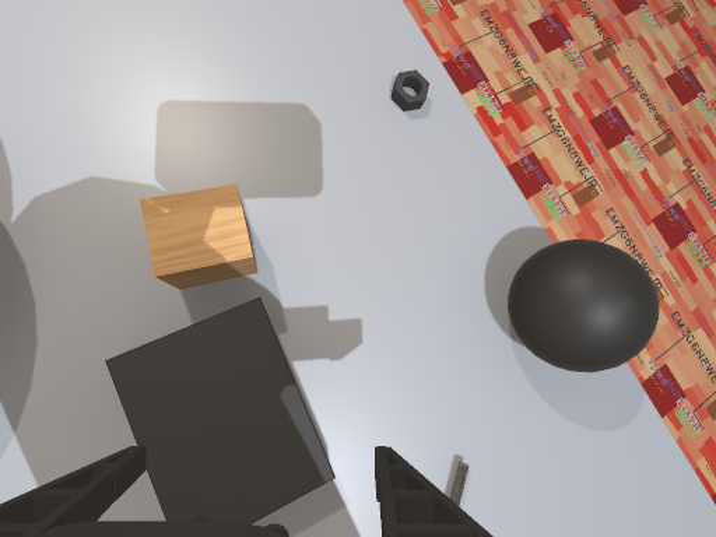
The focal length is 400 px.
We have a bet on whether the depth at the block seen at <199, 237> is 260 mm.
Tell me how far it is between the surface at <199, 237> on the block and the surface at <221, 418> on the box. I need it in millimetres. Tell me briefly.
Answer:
I'd say 78 mm.
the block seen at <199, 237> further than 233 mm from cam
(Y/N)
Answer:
N
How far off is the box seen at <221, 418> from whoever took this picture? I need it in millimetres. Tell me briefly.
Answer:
I'd say 174 mm.
